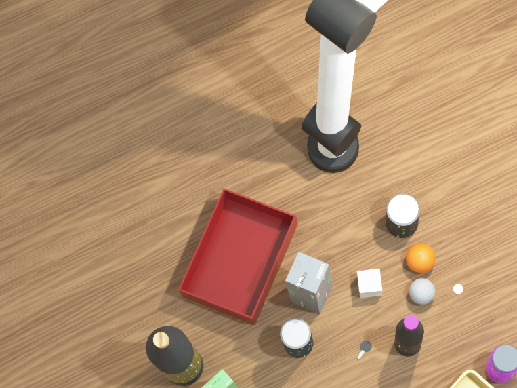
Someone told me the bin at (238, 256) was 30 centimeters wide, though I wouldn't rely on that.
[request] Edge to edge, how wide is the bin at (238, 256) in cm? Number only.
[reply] 19
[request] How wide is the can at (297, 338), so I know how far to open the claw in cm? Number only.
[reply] 6
